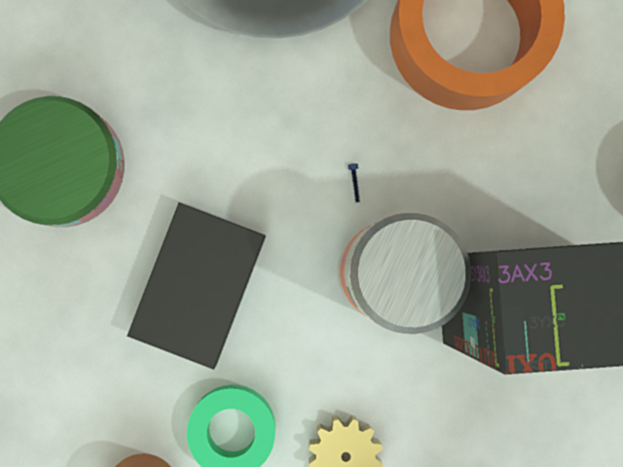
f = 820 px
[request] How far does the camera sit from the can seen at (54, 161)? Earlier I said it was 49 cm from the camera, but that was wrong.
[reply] Approx. 52.6 cm
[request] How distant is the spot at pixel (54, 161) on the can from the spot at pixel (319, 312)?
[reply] Approx. 20.3 cm
